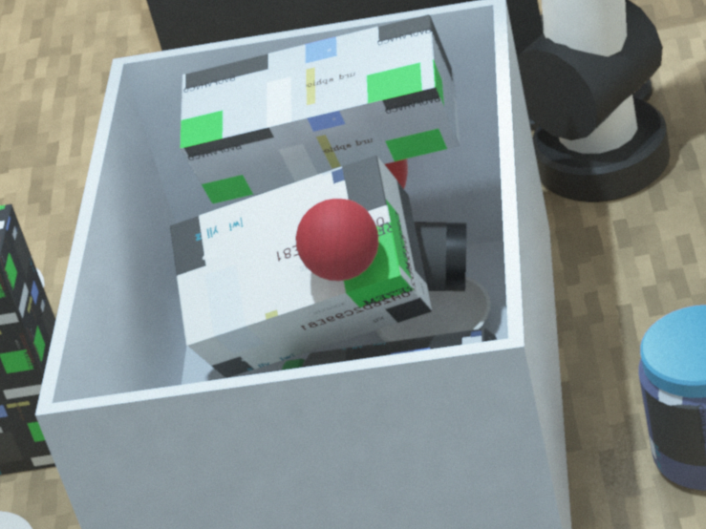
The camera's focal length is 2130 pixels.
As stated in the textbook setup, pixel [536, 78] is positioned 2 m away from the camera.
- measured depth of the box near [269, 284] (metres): 1.8
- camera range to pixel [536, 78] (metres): 2
